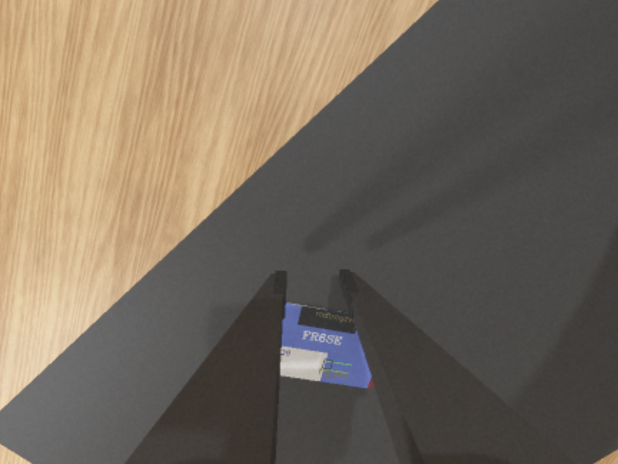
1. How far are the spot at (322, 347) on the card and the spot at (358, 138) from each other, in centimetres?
13
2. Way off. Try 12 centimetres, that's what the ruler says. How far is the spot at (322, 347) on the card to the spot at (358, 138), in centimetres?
12
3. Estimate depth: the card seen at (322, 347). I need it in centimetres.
17
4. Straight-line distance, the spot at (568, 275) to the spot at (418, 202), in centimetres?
10
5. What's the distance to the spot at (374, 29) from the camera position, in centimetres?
12
